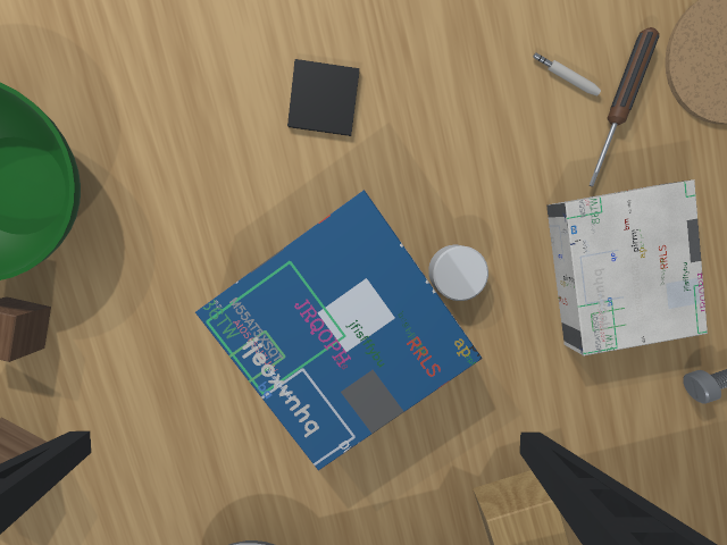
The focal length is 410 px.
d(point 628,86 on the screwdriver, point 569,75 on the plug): 4 centimeters
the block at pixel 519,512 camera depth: 28.8 centimeters
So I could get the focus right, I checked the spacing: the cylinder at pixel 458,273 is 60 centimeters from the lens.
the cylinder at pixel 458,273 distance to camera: 60 centimeters
